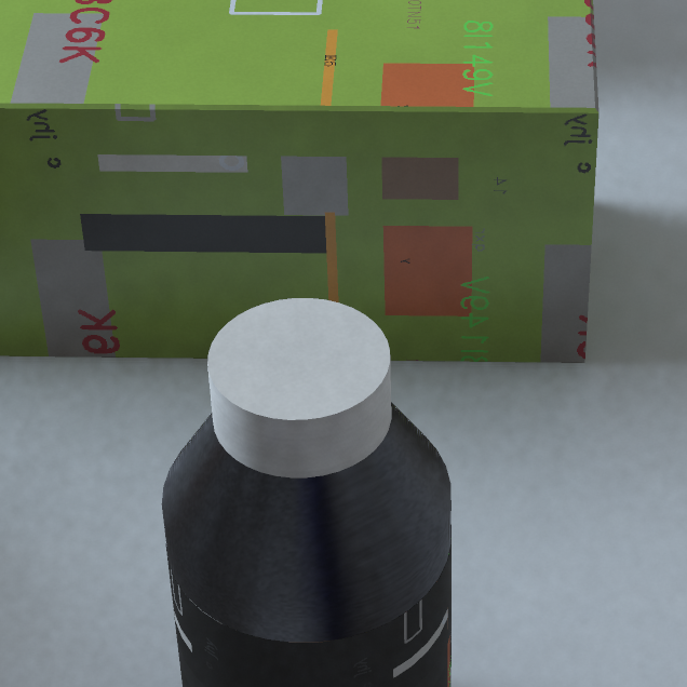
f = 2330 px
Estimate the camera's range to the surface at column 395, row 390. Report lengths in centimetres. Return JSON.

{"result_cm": 52.8}

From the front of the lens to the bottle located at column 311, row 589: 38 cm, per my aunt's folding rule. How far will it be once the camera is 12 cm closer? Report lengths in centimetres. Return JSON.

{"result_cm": 26}

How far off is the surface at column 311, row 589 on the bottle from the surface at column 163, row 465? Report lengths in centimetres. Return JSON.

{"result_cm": 13.2}

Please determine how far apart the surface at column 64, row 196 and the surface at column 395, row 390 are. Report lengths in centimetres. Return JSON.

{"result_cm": 8.6}

